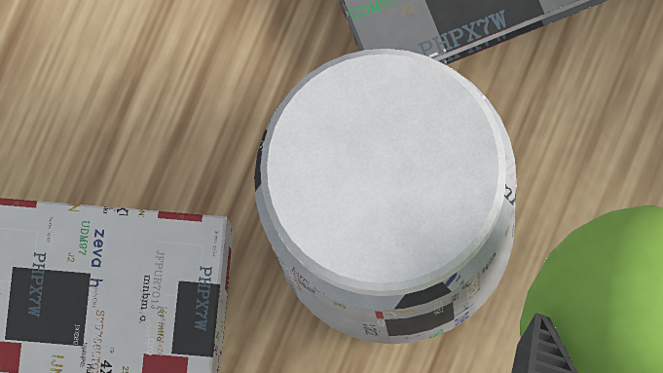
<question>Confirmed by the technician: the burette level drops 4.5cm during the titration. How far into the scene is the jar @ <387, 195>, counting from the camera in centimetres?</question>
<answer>Approximately 93.2cm</answer>
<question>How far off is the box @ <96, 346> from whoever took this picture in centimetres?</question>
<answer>Approximately 101cm</answer>
